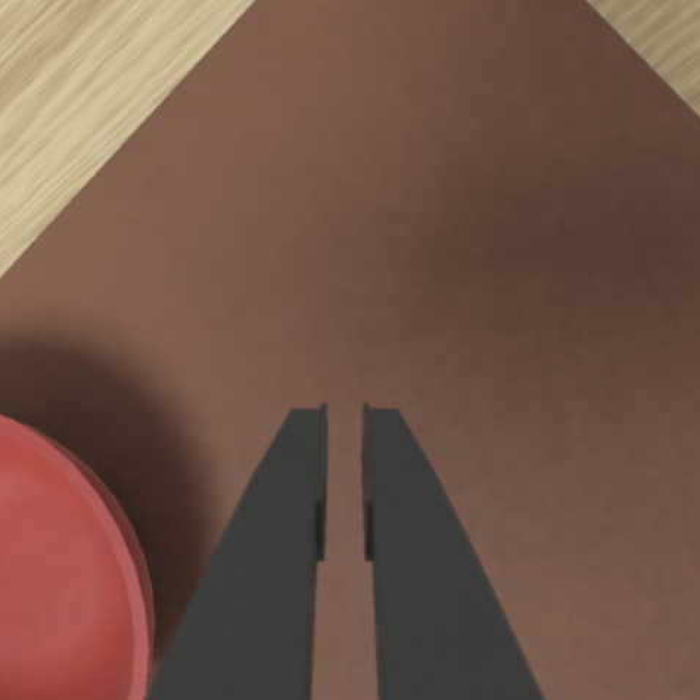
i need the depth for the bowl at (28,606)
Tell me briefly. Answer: Depth: 0.164 m.
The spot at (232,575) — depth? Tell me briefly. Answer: Somewhere near 0.062 m.
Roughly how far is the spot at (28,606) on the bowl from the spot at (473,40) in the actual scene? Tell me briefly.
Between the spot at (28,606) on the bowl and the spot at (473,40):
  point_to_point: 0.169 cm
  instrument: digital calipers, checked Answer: It looks closer to 0.169 m, so I'd double-check that 0.169 cm.
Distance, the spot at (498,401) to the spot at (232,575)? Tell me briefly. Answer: The distance is about 0.089 m.
